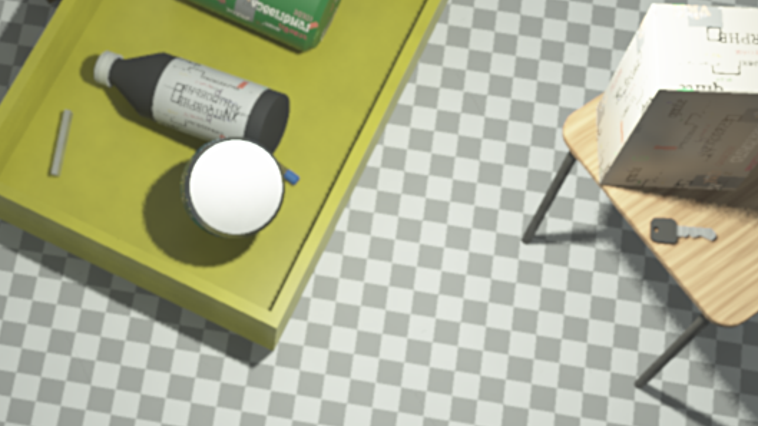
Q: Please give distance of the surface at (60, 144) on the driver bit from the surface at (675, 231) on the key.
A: about 55 cm
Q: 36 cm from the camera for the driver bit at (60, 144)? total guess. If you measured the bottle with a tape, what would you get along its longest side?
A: about 18.2 cm
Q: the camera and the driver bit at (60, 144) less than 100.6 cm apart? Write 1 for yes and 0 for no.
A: 0
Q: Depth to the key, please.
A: about 116.7 cm
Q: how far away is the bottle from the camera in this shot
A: about 139.9 cm
